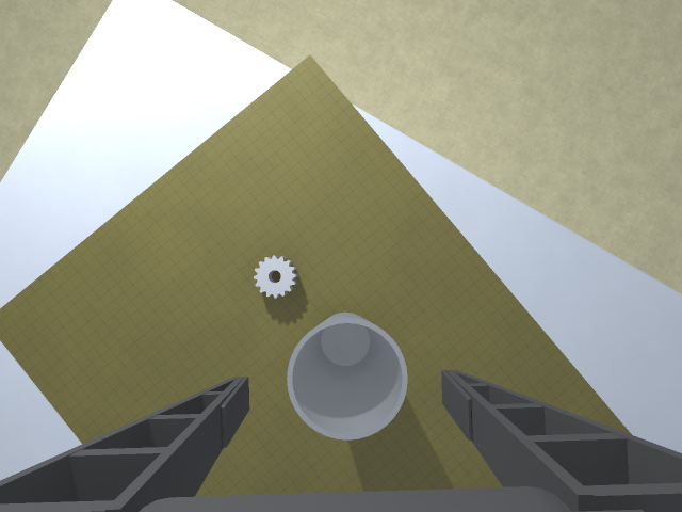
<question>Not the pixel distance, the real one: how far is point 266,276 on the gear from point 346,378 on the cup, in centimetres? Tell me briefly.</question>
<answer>That's roughly 10.2 centimetres.</answer>
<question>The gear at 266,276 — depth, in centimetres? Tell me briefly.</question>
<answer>I'd say 28.1 centimetres.</answer>
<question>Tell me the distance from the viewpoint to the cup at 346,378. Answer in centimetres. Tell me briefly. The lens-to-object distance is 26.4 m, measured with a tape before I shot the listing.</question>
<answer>It looks closer to 26.4 centimetres, so I'd double-check that 26.4 m.</answer>
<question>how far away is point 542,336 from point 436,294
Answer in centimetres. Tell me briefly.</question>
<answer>It's about 9.7 centimetres.</answer>
